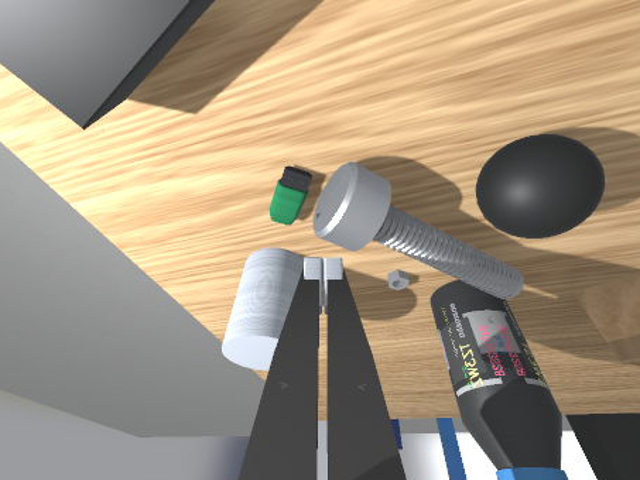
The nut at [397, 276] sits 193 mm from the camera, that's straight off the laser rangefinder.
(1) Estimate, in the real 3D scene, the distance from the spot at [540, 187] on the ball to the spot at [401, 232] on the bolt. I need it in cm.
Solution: 5.3 cm
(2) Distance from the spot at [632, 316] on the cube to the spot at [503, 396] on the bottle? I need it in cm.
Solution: 10.6 cm
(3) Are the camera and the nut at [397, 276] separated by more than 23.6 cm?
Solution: no
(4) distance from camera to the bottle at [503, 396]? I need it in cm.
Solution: 15 cm
